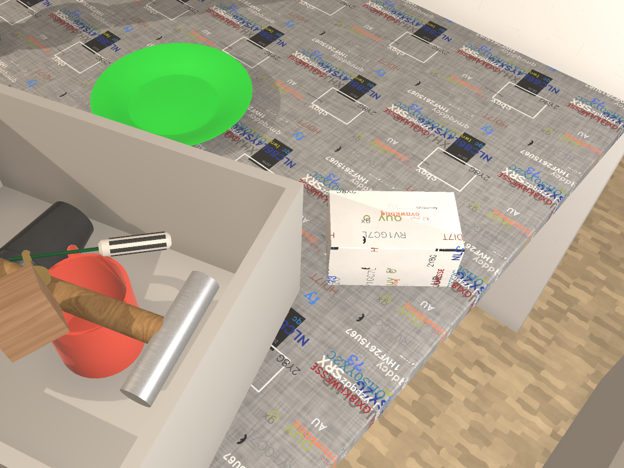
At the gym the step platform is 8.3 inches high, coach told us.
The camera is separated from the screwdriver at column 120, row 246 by 23.1 inches.
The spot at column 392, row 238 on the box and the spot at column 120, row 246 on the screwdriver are 10.5 inches apart.
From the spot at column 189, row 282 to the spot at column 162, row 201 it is 6.2 inches.
